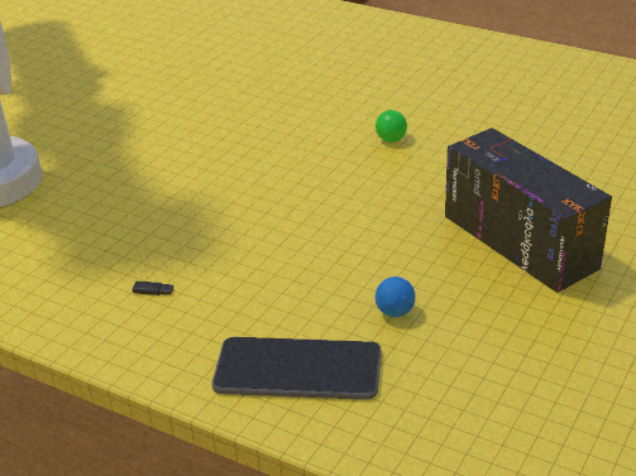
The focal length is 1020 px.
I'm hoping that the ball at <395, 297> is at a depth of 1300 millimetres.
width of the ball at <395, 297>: 38 millimetres
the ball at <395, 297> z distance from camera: 976 millimetres
